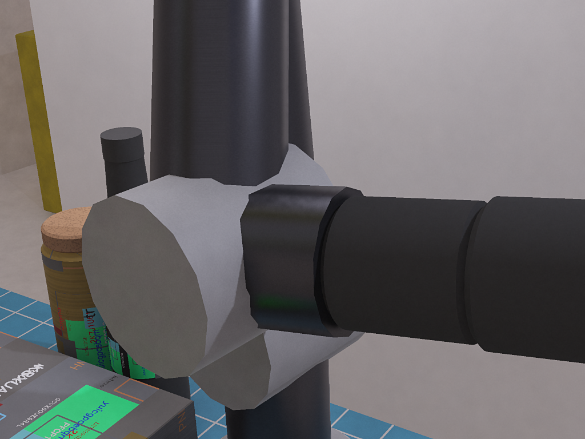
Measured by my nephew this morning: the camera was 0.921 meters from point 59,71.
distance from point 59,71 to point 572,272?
0.74 meters.
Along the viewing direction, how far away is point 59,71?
0.921 meters.
